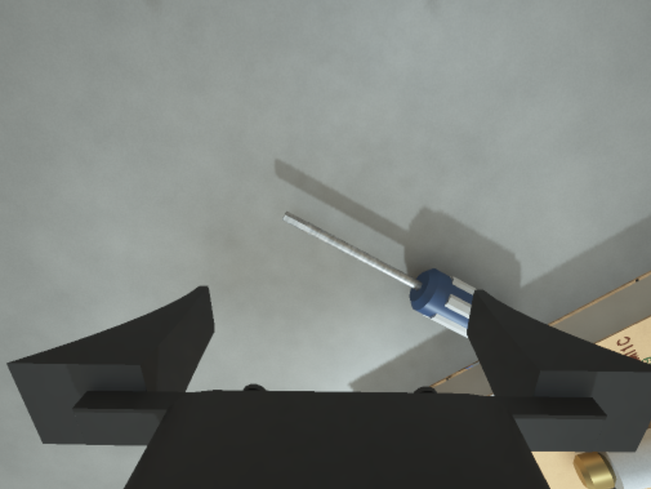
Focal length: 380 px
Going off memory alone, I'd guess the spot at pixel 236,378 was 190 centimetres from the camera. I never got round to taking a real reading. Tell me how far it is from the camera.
Its depth is about 20.7 centimetres.
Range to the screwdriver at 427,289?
Around 16.1 centimetres.
